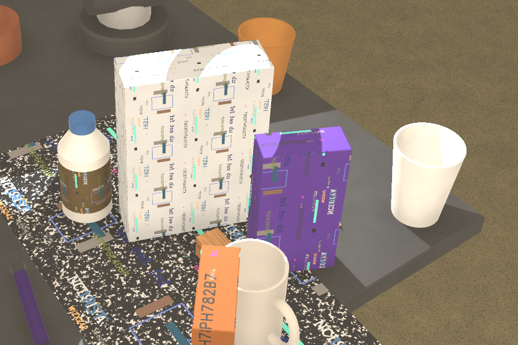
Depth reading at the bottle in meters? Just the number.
1.056
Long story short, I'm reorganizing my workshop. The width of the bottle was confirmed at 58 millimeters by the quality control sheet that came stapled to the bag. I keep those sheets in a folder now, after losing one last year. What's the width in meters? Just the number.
0.058
